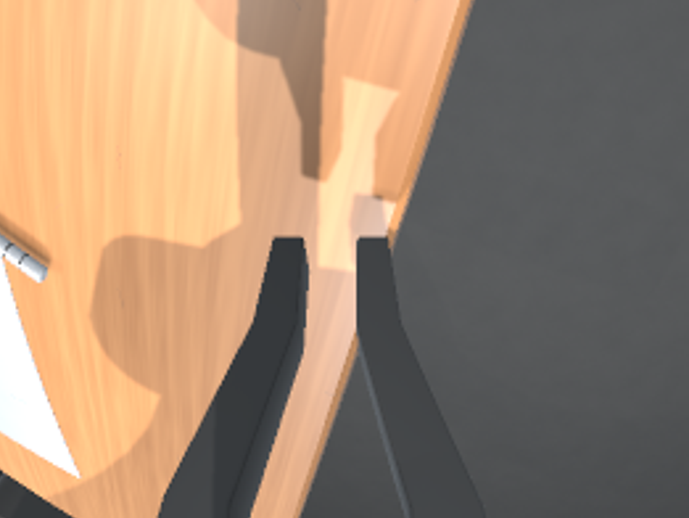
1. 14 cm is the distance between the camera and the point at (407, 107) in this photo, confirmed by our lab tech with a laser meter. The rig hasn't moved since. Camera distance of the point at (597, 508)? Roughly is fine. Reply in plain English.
181 cm from the camera.
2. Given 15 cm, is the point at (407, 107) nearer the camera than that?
yes
